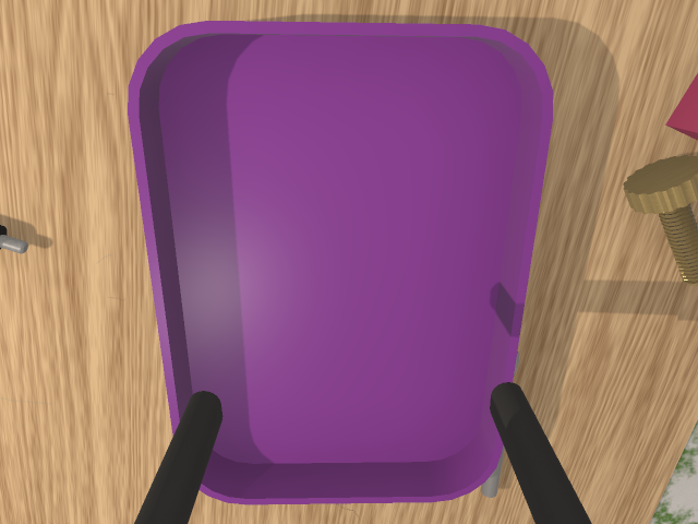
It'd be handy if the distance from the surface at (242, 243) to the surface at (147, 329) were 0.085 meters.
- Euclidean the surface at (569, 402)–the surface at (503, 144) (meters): 0.139
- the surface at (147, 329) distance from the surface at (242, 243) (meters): 0.064
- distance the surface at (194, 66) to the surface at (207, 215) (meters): 0.059
